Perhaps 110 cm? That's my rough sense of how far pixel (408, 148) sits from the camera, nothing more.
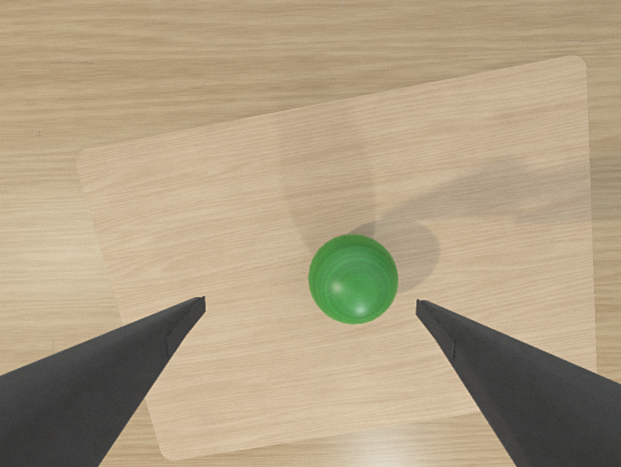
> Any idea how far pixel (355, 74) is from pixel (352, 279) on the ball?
16.1 cm.
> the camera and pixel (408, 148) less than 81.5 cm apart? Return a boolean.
True
